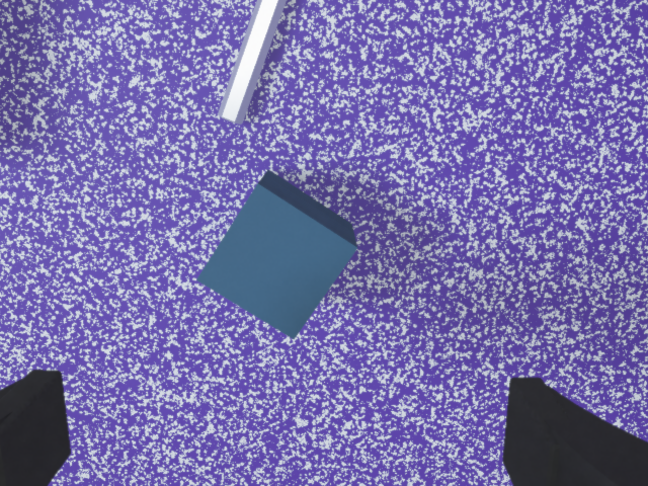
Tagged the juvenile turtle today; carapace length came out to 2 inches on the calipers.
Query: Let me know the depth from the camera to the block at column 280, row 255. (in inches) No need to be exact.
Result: approximately 7 inches
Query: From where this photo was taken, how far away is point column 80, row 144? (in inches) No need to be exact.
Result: approximately 7 inches
